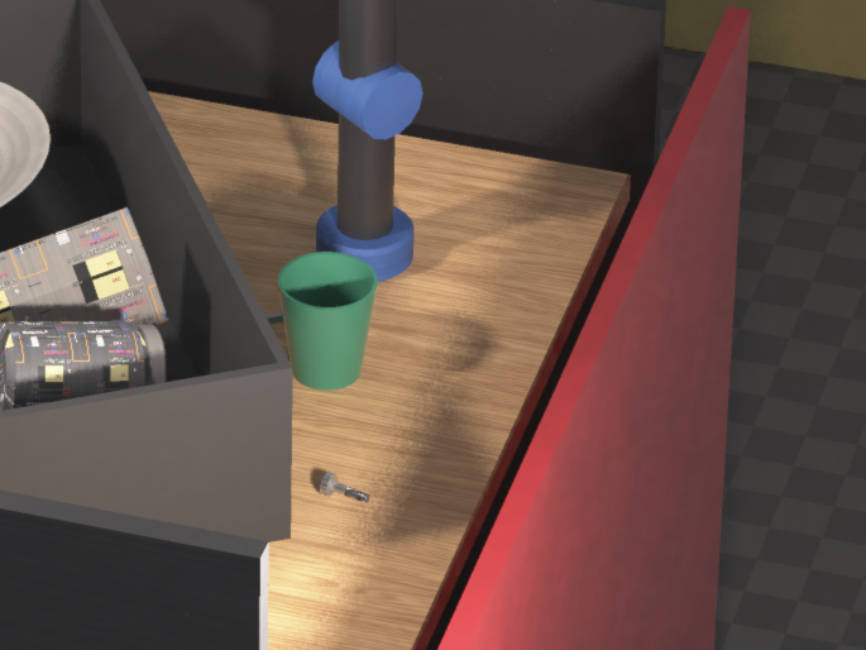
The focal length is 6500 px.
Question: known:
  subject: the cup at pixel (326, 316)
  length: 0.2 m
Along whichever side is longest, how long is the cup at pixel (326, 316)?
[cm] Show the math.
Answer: Actual span = 20.0 cm (your figure)
Answer: 20.0 cm
